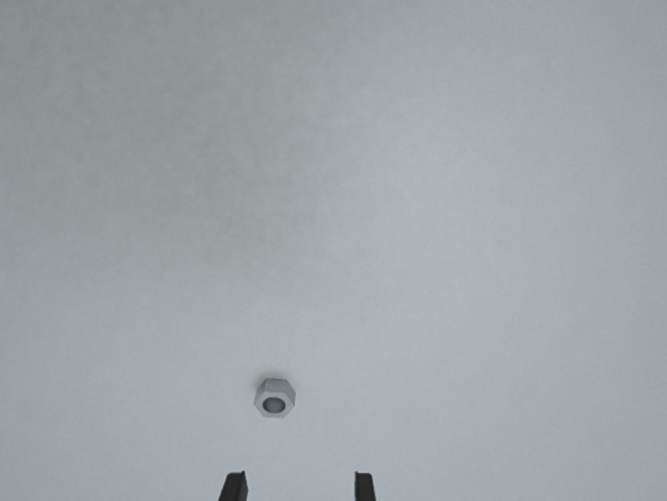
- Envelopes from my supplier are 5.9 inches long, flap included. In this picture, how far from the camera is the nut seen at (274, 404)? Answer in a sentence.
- Its depth is about 7.9 inches.
